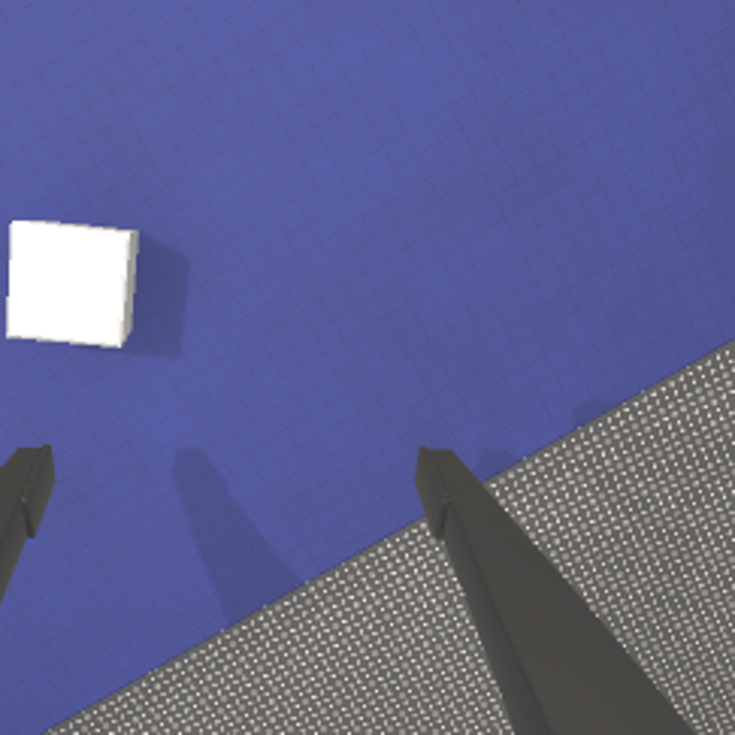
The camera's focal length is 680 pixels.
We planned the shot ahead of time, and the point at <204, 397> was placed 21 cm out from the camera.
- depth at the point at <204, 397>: 21 cm.
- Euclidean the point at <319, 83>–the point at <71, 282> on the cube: 9.3 cm.
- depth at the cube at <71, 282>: 16.4 cm.
